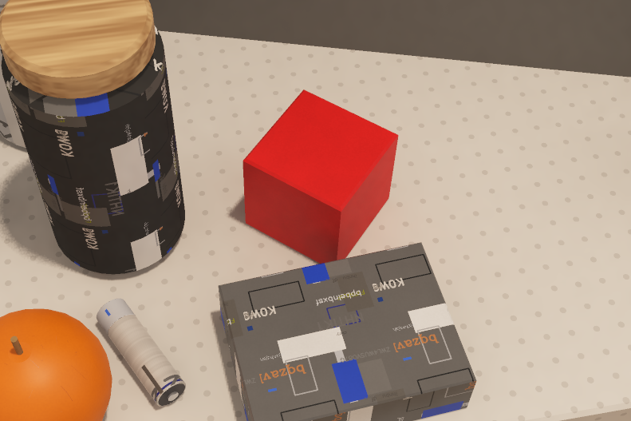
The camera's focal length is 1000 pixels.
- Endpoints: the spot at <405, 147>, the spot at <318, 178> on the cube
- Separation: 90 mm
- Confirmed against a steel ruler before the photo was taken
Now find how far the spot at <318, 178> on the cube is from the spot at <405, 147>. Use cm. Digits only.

9

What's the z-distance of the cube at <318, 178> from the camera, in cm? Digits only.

42.9

